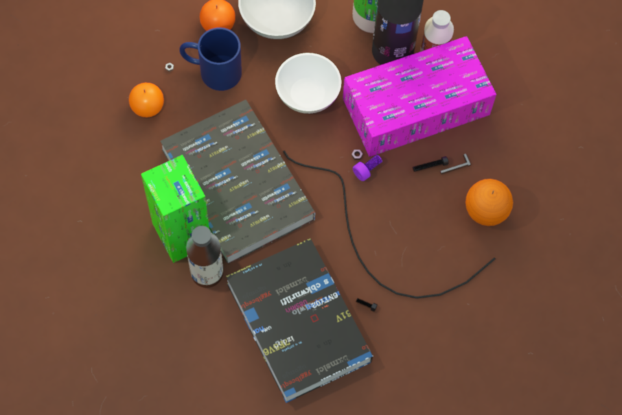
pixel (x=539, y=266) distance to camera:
218 centimetres
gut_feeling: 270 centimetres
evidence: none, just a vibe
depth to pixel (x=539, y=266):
218 centimetres
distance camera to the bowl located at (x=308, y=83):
231 centimetres
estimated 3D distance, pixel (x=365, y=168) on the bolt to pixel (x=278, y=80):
22 centimetres
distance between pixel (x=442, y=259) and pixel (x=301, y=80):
41 centimetres
